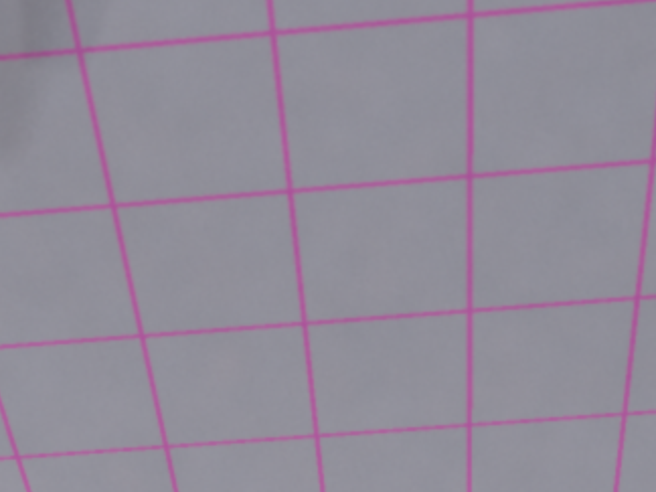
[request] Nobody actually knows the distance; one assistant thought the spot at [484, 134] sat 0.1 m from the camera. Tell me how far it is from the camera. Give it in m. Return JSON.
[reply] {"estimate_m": 0.116}
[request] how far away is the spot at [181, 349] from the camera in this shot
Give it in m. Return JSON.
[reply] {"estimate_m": 0.132}
